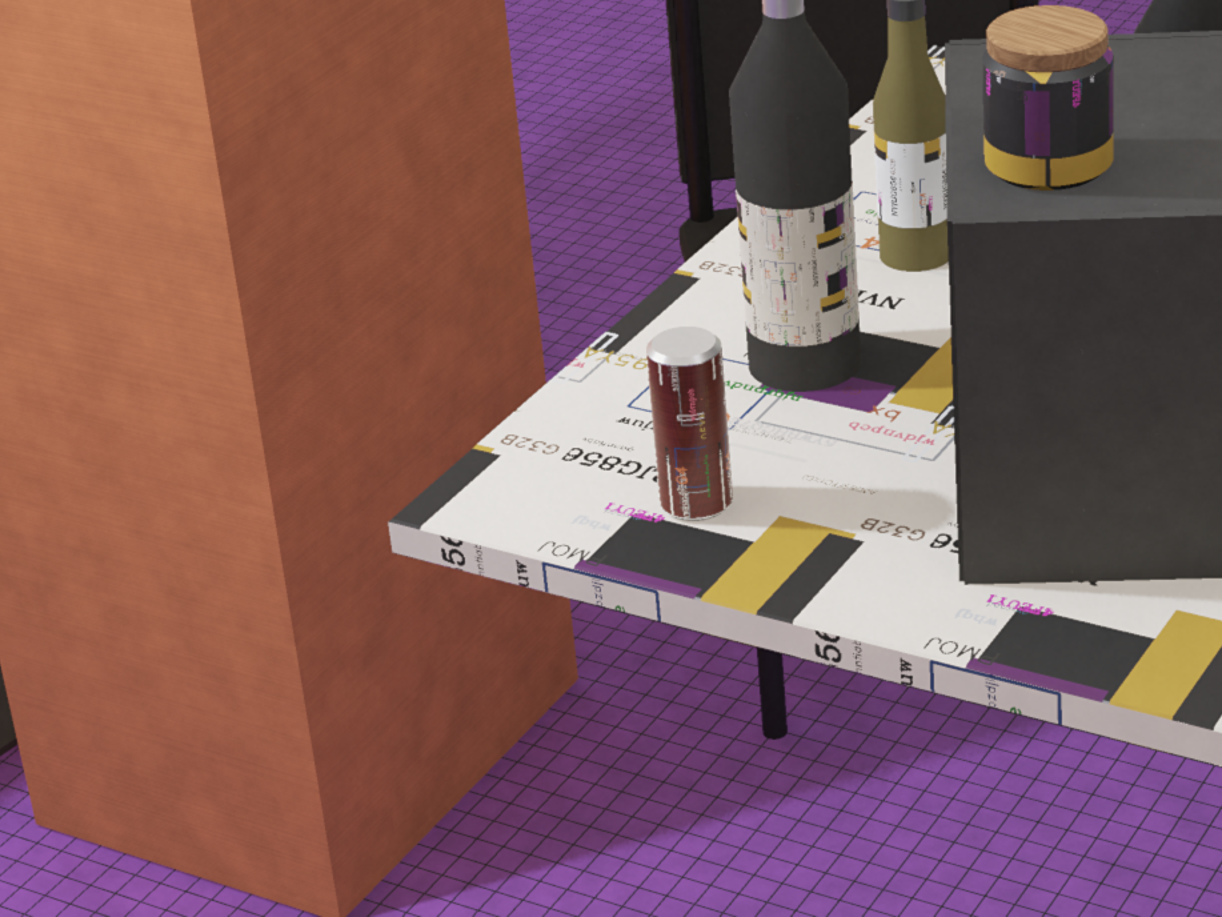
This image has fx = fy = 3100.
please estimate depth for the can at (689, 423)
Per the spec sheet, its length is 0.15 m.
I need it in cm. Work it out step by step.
Actual size: about 15.0 cm (your figure)
Edge pixels: (682, 326), (698, 520)
Apparent size = sqrt((698 - 682)^2 + (520 - 326)^2) = 195 px
Distance = focal length * actual size / apparent size = 3100 * 15.0 / 195 = 238.5 cm
